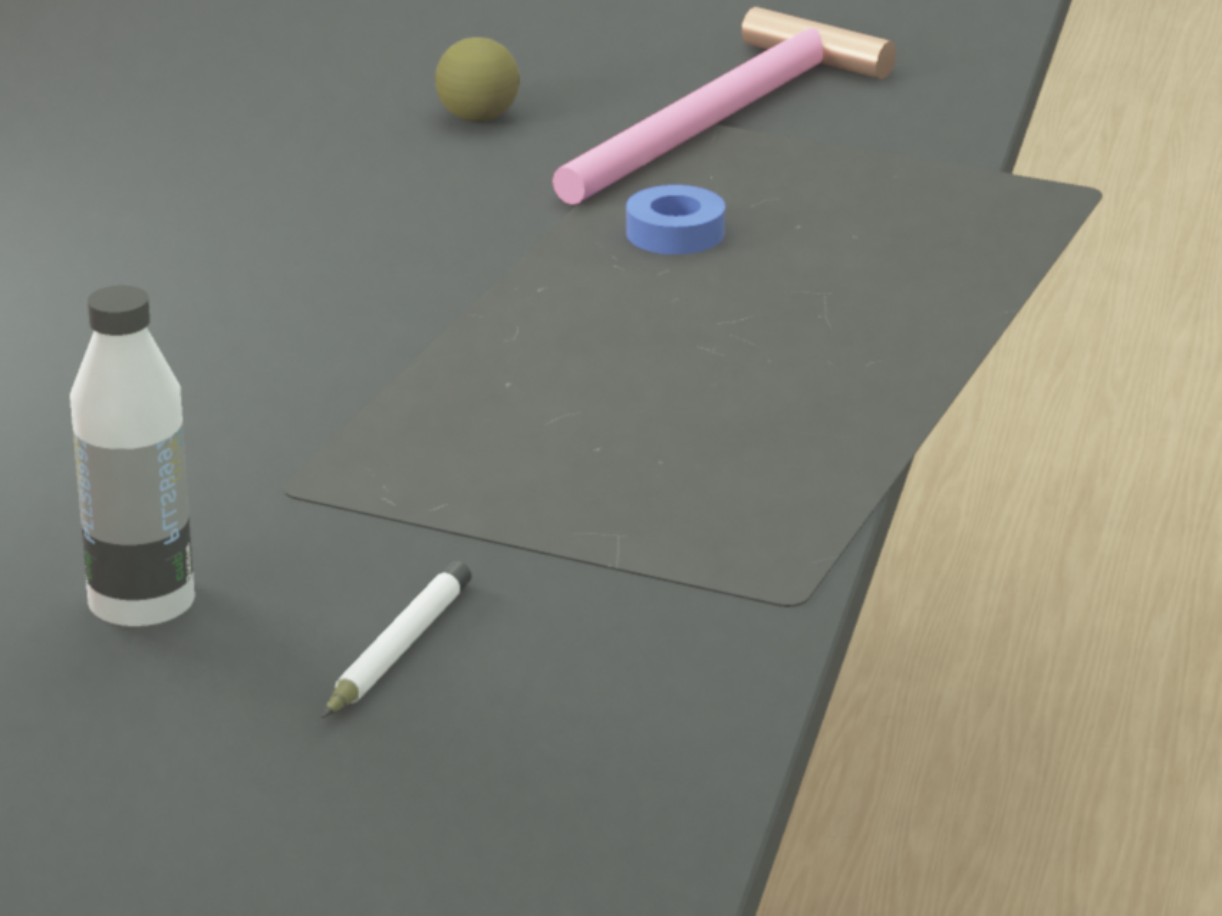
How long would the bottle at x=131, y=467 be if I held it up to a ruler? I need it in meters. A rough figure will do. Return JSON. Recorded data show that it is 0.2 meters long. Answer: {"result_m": 0.2}
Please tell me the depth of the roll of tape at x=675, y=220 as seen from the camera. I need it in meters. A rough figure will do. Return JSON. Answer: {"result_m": 2.4}
